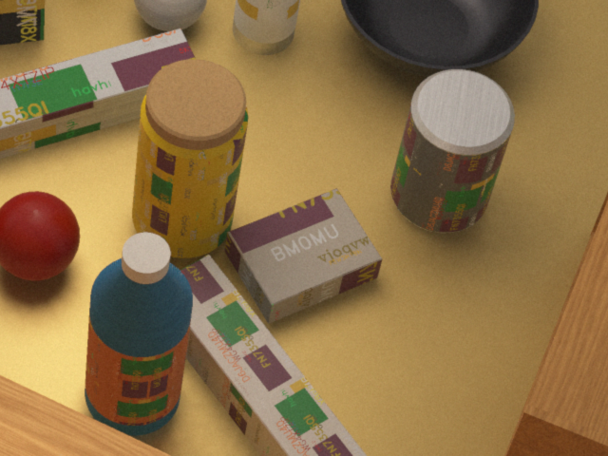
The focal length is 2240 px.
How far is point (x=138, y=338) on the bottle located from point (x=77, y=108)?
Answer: About 0.27 metres
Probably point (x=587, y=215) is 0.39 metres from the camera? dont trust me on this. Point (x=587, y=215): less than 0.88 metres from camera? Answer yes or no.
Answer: No
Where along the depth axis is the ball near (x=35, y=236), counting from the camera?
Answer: About 1.54 metres
